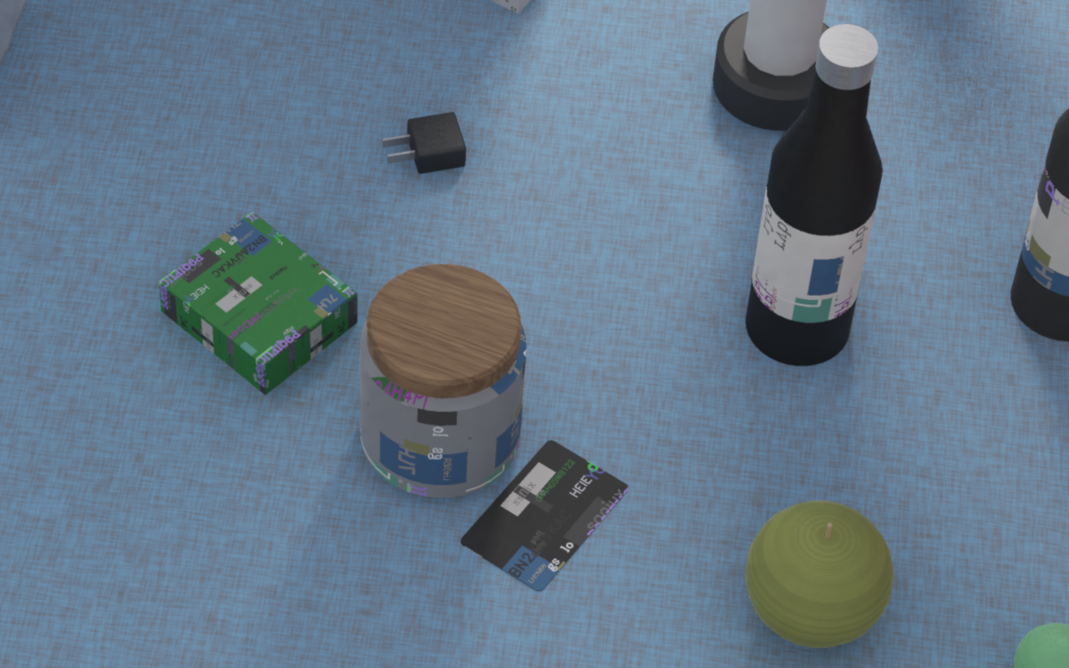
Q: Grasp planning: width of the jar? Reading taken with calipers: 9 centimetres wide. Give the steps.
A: Actual size = 9.0 cm (your figure)
There's nothing to calculate: the width is 9.0 cm.
